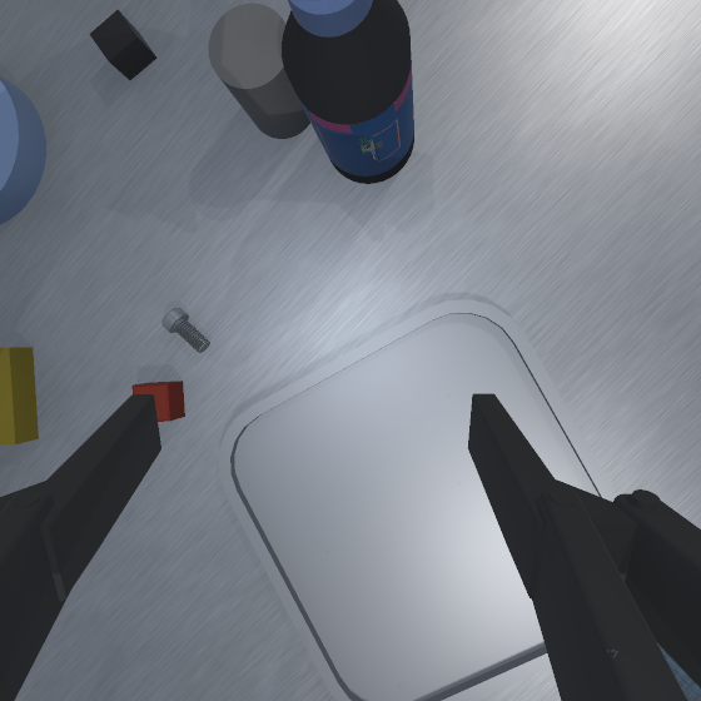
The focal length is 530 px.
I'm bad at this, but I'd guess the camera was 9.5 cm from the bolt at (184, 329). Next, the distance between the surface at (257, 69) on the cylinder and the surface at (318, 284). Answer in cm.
About 12 cm
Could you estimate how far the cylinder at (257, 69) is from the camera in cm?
About 26 cm
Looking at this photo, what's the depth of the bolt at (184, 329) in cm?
About 32.4 cm
